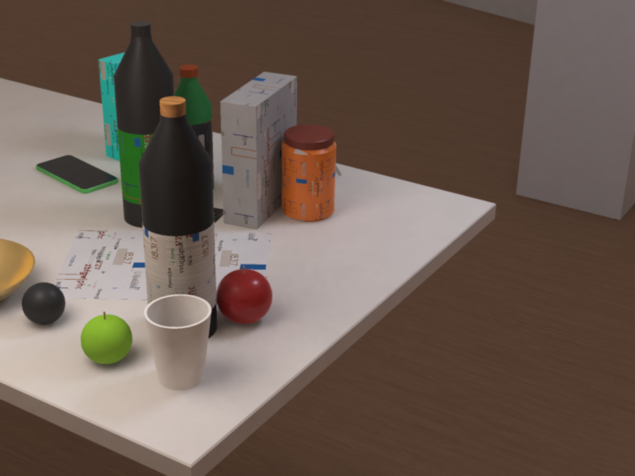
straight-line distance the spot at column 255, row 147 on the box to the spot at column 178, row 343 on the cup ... 45.2 cm.
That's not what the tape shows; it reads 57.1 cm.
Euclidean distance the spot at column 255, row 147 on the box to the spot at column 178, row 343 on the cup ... 57.1 cm.
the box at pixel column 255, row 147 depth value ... 197 cm.
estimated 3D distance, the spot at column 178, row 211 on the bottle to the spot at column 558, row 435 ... 163 cm.
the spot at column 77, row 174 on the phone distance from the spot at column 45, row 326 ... 61.6 cm.
